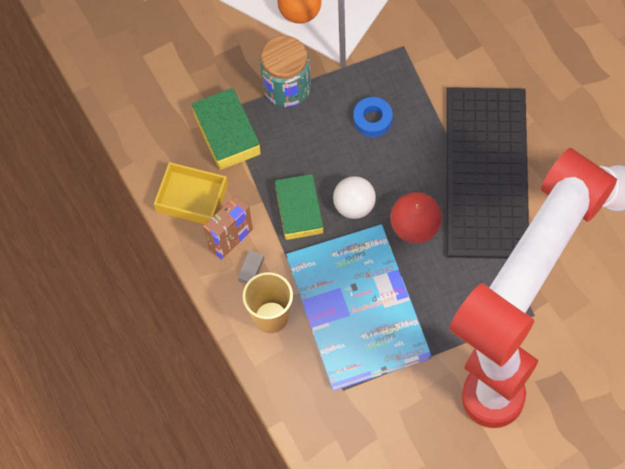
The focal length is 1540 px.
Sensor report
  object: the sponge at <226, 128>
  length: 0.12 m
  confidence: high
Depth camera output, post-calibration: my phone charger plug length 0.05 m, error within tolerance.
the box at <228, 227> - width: 0.09 m
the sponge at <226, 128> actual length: 0.12 m
